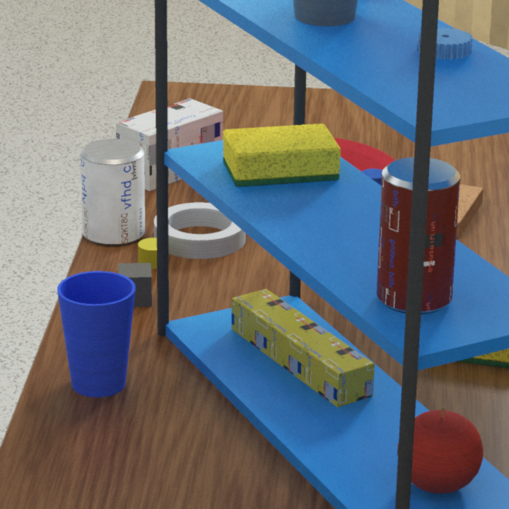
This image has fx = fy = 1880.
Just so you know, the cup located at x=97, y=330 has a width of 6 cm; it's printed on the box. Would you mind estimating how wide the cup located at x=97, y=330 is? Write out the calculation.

True size ≈ 6.0 cm, as given
No estimate is needed, so the answer is 6.0 cm.
